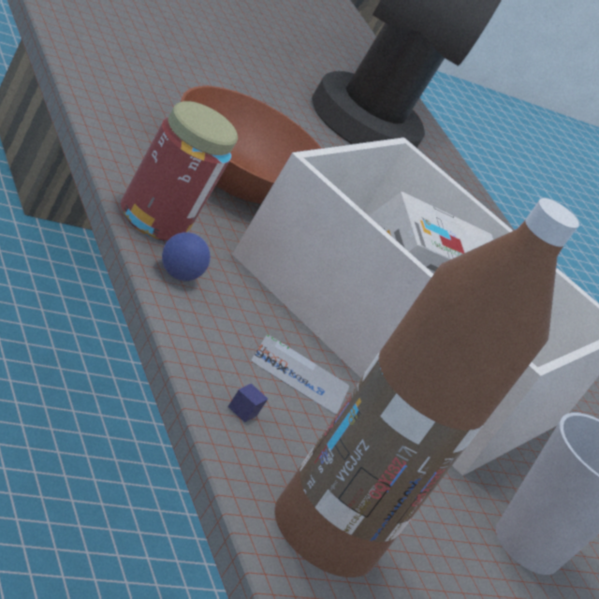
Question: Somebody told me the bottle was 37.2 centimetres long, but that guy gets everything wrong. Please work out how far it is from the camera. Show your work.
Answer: True size ~ 31.7 cm
Edge pixels: (302, 557), (565, 208)
Size in the image = sqrt((565 - 302)**2 + (557 - 208)**2) = 437 px
Focal length ~ 1430 px
Distance = focal length * true size / size in the image = 1430 * 31.7 / 437 = 103.7 cm
